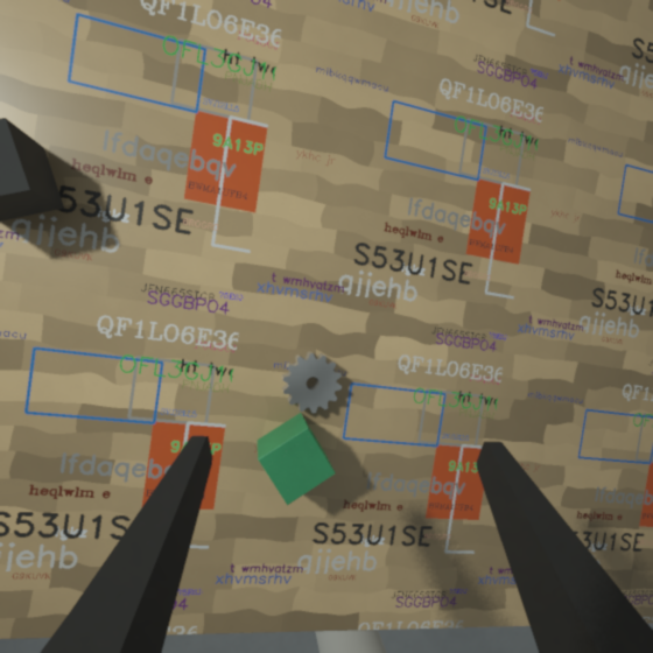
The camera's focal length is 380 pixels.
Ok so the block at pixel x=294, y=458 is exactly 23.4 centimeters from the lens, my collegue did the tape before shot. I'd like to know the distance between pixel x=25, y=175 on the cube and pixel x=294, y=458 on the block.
21.4 centimeters.
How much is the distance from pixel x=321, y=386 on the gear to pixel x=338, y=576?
14.7 centimeters.
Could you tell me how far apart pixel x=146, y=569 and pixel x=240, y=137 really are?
24.6 centimeters.
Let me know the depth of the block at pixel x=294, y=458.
23.4 centimeters.
